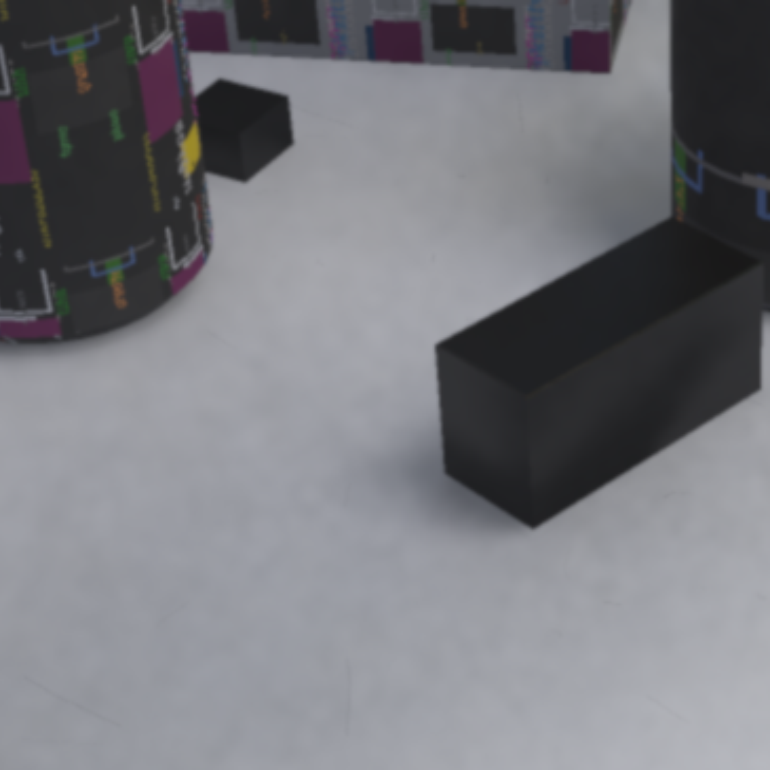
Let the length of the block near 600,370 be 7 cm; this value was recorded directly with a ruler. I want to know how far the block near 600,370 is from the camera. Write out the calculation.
Physical size = 7.0 cm (as stated)
Edges: (443, 459), (763, 284)
Size in the image = √((763 - 443)² + (459 - 284)²) = 365 px
Focal length ≈ 2440 px
Distance = focal length × physical size / size in the image = 2440 × 7.0 / 365 = 46.8 cm
